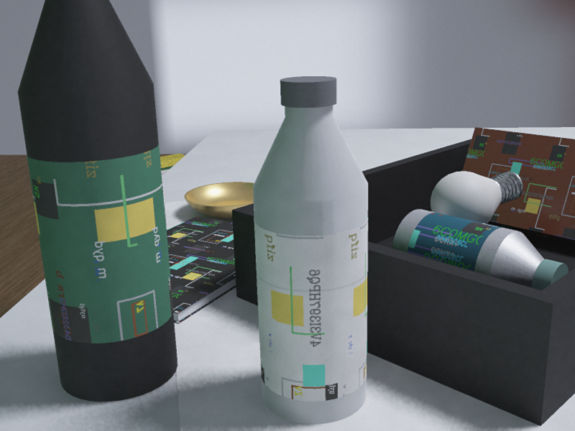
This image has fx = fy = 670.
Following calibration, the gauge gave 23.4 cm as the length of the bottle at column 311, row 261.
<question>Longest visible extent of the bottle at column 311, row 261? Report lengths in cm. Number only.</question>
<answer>23.4</answer>
